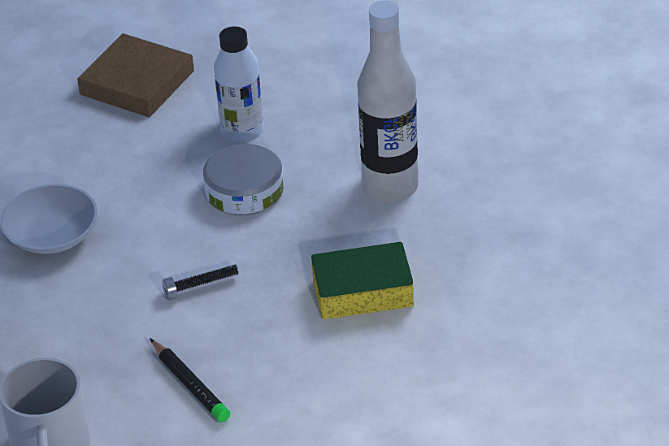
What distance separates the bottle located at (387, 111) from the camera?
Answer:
218 centimeters.
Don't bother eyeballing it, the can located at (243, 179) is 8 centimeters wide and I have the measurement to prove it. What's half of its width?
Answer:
4 centimeters.
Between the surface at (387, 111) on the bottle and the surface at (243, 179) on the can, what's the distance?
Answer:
17 centimeters.
